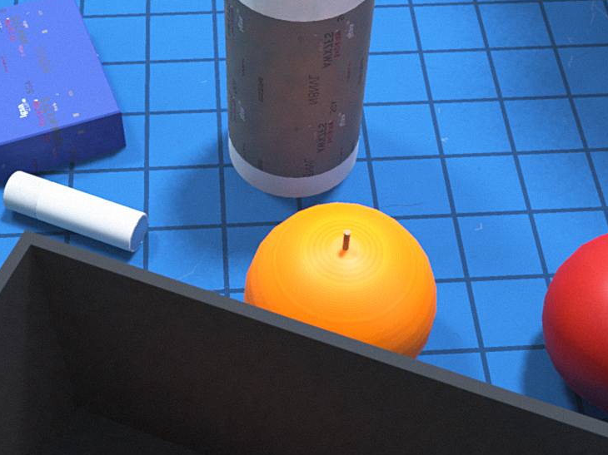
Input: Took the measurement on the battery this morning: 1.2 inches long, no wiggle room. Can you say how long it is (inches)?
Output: 1.2 inches
